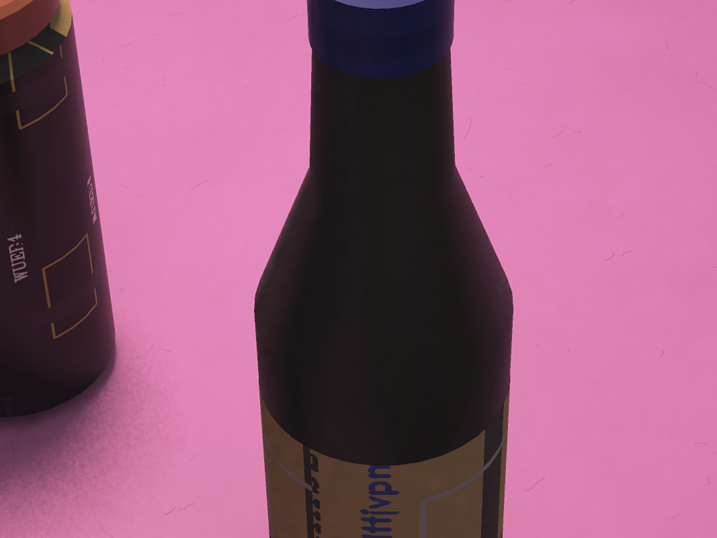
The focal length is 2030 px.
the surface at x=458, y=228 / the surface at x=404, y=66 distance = 4.9 cm
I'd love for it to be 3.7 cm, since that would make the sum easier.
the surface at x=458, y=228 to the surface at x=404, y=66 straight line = 4.9 cm
